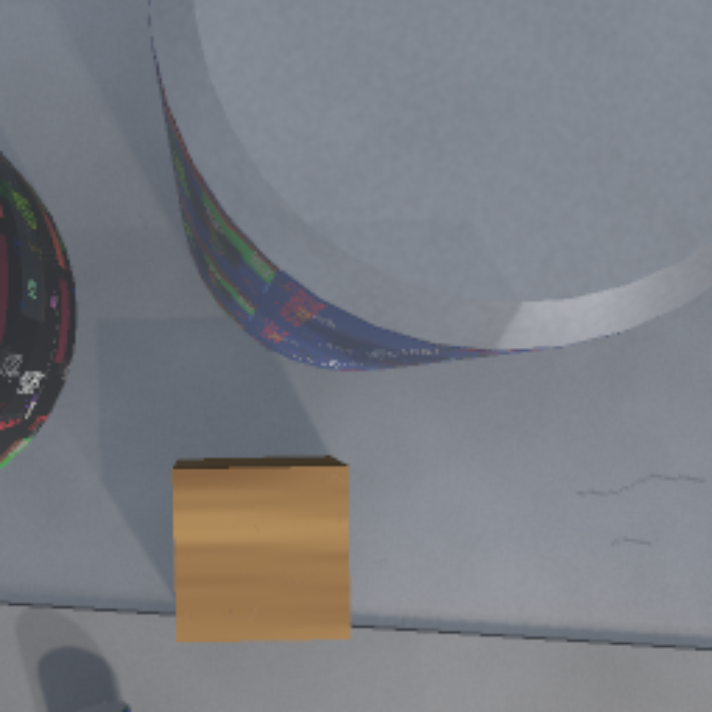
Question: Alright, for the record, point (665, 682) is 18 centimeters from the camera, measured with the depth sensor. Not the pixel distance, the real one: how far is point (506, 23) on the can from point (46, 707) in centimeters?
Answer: 12.7 centimeters

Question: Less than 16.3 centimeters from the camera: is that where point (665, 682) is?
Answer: no

